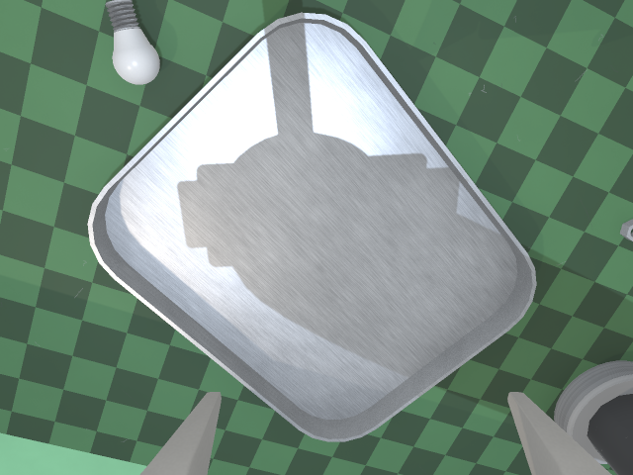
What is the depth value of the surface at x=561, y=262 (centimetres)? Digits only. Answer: 31.9
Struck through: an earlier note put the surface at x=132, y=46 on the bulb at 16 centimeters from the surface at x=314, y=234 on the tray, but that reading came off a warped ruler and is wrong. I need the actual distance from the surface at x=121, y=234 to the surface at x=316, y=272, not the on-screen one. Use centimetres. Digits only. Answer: 12.9
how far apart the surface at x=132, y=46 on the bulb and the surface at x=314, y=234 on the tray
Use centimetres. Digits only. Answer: 14.9
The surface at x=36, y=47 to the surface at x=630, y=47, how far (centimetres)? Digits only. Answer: 34.9
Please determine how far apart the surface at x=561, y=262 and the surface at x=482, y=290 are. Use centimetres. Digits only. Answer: 6.1
